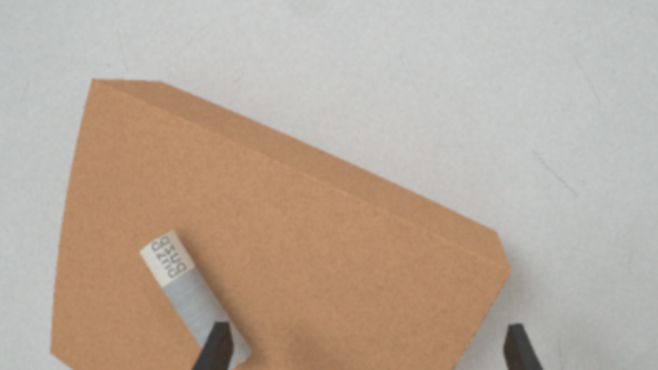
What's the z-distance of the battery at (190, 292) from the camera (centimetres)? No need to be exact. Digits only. 19
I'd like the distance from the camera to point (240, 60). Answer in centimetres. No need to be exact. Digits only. 25
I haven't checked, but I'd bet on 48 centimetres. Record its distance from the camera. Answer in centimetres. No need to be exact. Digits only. 25
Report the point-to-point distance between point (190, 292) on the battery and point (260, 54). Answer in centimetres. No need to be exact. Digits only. 13
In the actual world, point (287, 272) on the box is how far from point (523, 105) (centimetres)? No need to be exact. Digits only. 14
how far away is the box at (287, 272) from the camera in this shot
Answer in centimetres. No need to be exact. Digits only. 19
